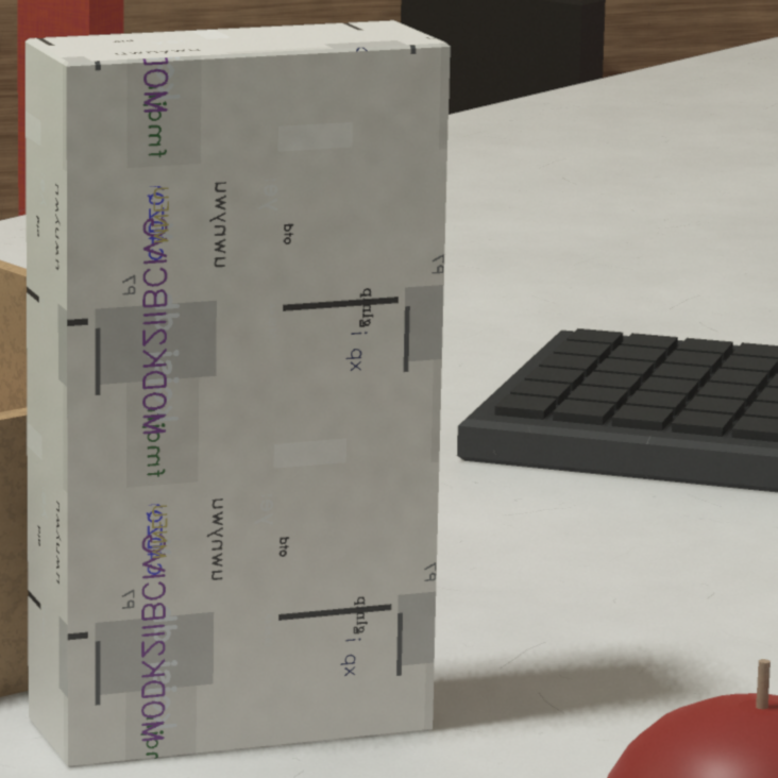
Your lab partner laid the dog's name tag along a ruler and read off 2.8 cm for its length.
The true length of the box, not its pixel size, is 17.9 cm.
